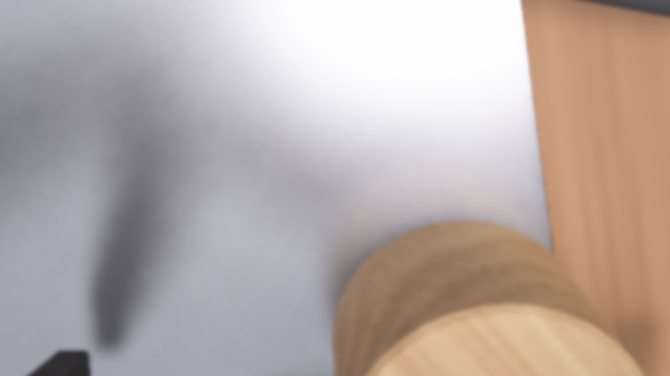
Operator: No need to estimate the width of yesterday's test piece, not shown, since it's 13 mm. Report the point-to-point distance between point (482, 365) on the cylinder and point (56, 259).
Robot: 65 mm.
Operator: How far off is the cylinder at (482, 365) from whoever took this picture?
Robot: 104 mm.
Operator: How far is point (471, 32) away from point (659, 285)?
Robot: 49 mm.
